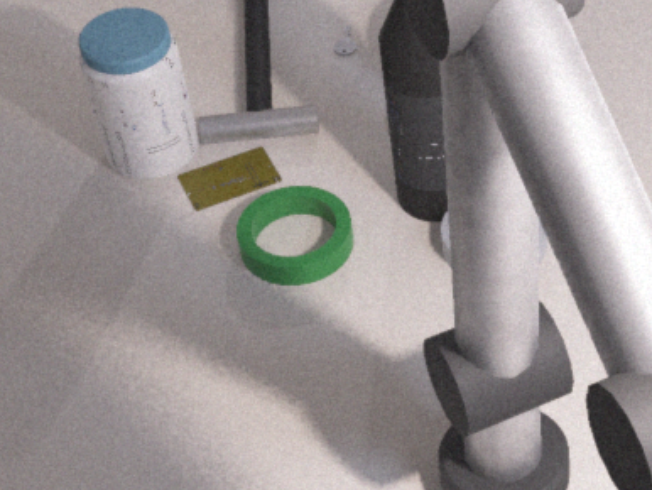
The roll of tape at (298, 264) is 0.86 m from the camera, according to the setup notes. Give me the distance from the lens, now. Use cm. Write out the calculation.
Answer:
Distance = 86.0 cm (your figure)
No estimate is needed, so the answer is 86.0 cm.
